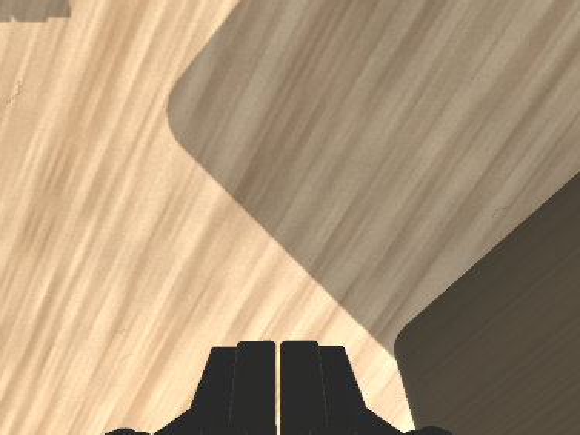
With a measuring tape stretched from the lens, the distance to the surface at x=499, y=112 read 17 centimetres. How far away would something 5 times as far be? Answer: 85 centimetres
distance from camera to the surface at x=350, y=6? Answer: ~15.8 centimetres
